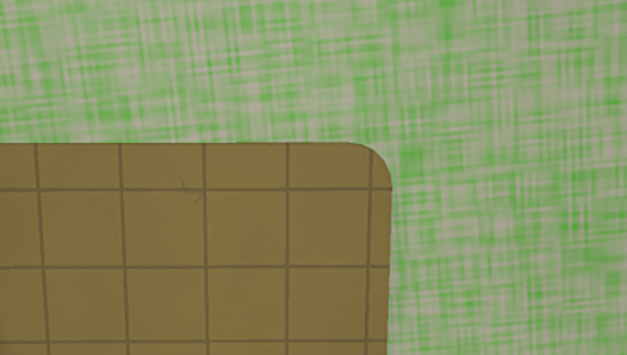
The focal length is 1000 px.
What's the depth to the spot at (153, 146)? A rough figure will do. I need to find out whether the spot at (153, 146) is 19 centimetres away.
23 centimetres
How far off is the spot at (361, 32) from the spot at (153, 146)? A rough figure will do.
5 centimetres
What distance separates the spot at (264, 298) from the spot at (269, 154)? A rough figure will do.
4 centimetres
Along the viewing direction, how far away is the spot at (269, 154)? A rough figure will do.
23 centimetres
